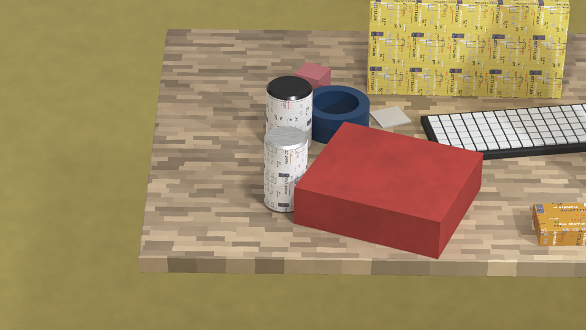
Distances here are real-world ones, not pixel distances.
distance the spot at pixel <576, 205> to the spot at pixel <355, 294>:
105 cm.
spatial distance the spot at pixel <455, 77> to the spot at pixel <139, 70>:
159 cm.
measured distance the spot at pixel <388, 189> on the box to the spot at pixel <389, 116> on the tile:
32 cm.
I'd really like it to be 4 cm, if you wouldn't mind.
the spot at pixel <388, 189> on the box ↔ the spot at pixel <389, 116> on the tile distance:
32 cm.
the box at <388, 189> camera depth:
277 cm.
